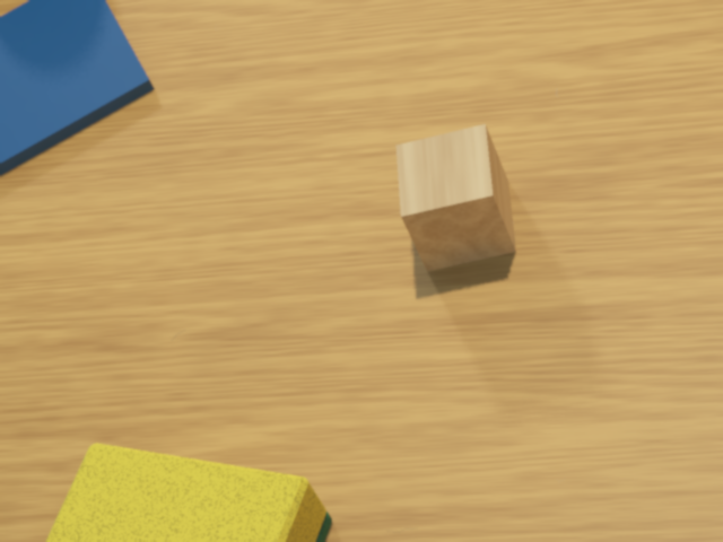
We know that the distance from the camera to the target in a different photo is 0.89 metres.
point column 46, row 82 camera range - 0.937 metres
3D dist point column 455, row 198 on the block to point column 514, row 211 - 0.042 metres
